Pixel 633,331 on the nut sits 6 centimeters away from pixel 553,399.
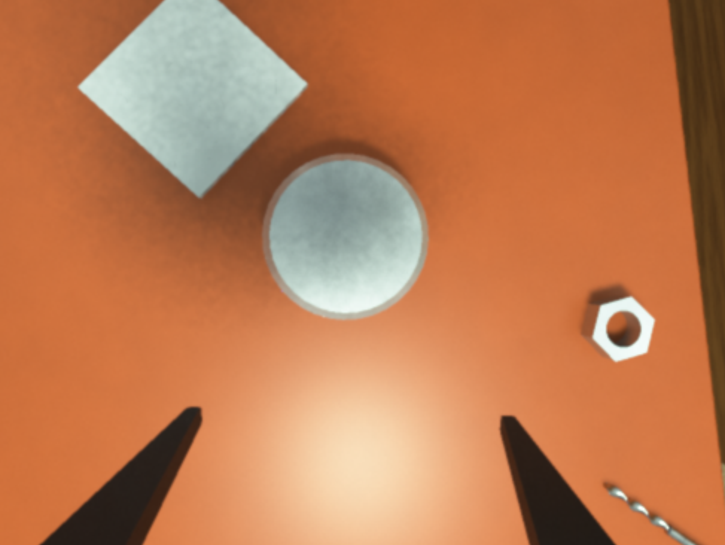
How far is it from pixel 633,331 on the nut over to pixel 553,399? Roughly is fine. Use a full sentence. Going straight from pixel 633,331 on the nut to pixel 553,399 covers 6 centimeters.
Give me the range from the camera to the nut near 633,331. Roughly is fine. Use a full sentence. The camera is separated from the nut near 633,331 by 34 centimeters.
